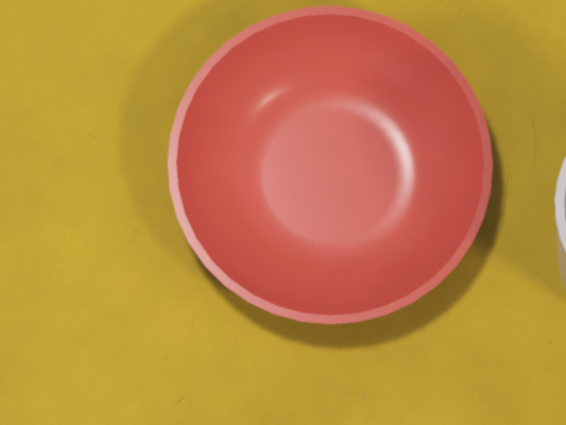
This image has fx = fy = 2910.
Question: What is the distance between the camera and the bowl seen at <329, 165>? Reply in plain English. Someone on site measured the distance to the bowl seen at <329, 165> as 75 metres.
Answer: It looks closer to 1.025 metres, so I'd double-check that 75 metres.

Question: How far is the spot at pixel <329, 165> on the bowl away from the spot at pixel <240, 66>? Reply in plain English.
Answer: Close to 0.047 metres.

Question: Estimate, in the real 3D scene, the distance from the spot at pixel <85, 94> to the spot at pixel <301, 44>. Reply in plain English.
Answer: ~0.079 metres

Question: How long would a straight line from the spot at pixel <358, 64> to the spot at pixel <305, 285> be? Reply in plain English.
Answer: They're about 0.081 metres apart.

